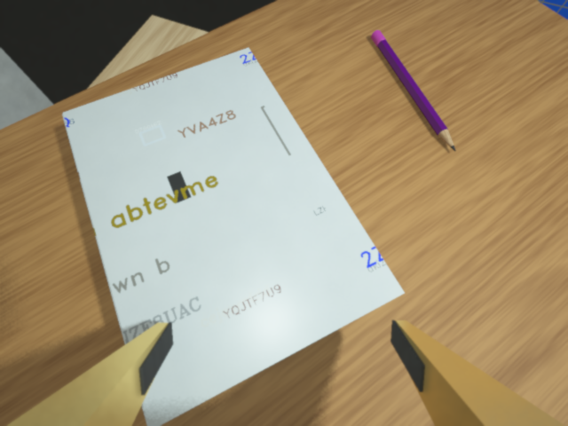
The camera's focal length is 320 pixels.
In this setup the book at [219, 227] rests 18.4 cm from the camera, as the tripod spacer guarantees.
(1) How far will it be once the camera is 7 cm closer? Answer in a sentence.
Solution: That would be 11.4 cm.
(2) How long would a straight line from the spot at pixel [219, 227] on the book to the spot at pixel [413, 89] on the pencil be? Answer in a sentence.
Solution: I get 18.6 cm.
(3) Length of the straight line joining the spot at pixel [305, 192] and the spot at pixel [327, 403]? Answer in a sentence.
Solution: It comes to 11.7 cm.
